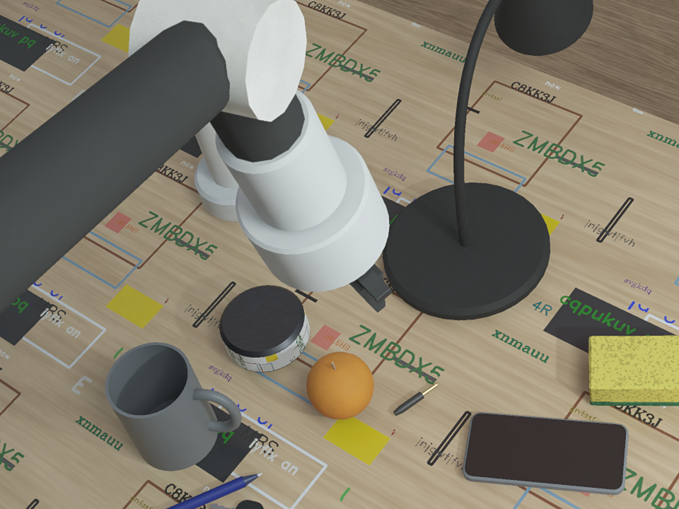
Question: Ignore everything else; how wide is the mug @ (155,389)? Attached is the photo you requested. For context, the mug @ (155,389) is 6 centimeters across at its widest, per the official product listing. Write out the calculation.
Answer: True size ≈ 6.0 cm (given)
Answer: 6.0 cm
